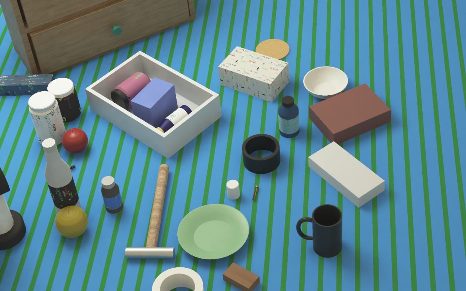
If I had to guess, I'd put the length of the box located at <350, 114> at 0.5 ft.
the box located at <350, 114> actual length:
0.6 ft.
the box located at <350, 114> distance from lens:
7.7 ft.
